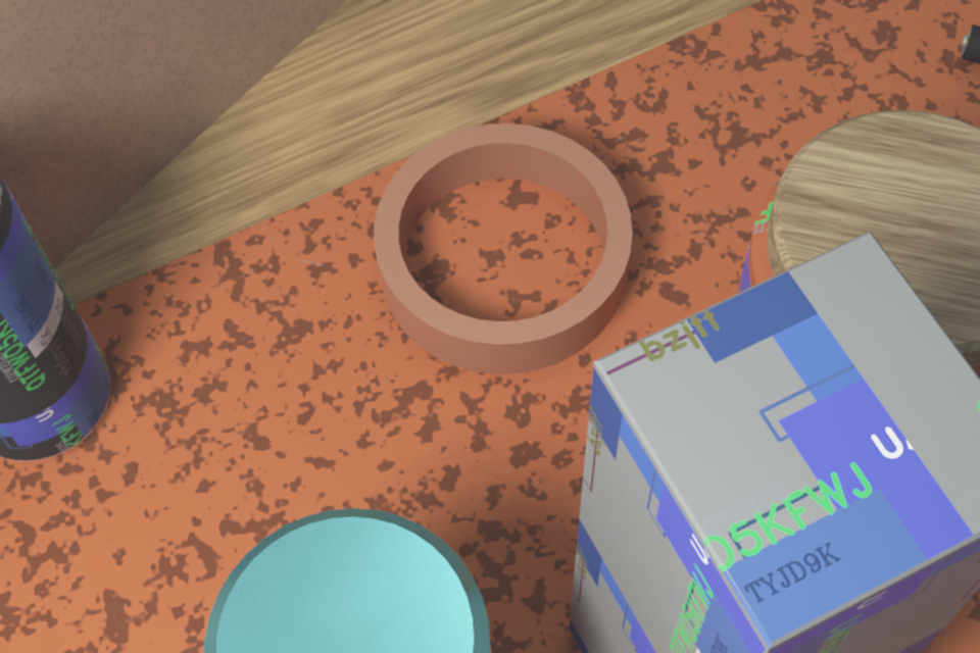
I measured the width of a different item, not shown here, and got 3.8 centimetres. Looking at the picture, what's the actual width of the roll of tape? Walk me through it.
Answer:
Depth ≈ 52.7 cm
Opposite edges: (375, 248), (630, 248)
Size in the image = 630 - 375 = 255 px
Focal length ≈ 1460 px
Real size = depth · size in the image / focal length = 52.7 · 255 / 1460 = 9.2 cm
